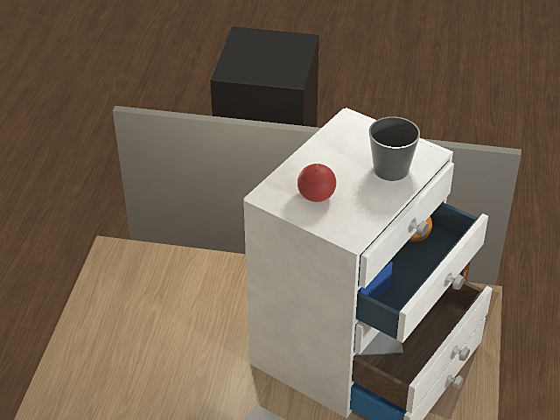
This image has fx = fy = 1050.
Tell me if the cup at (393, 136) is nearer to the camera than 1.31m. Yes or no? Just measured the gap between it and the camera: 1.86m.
No.

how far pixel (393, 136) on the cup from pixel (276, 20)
Roughly 2.48m.

